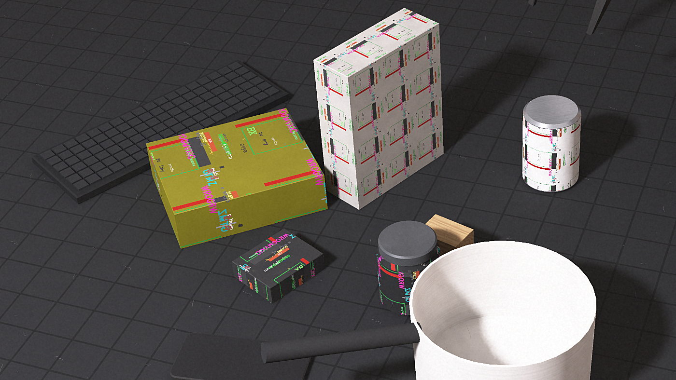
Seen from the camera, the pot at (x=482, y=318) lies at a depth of 5.3 feet.
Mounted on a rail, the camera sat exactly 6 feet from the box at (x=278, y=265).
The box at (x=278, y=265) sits 6 feet from the camera.
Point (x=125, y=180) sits 6.7 feet from the camera.
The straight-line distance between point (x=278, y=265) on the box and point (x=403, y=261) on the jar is 0.7 feet.
